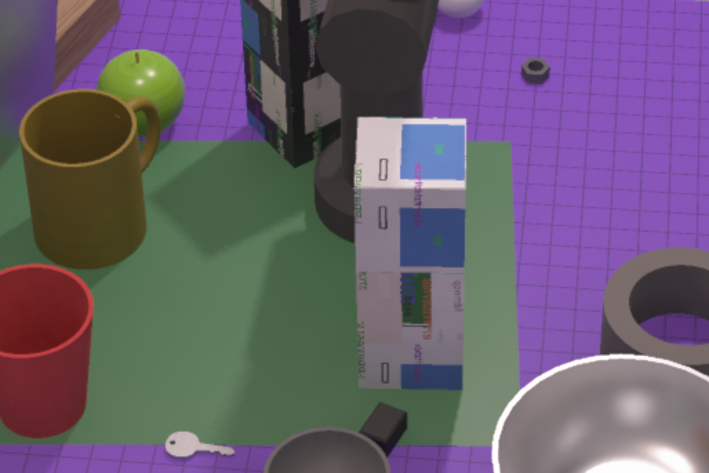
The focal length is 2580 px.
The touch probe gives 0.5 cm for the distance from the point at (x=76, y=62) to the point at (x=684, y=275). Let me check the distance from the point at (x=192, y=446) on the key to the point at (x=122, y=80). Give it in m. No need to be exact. approx. 0.3 meters
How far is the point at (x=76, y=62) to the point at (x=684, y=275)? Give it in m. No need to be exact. That 0.5 cm doesn't fit this picture. I'd estimate 0.5 meters.
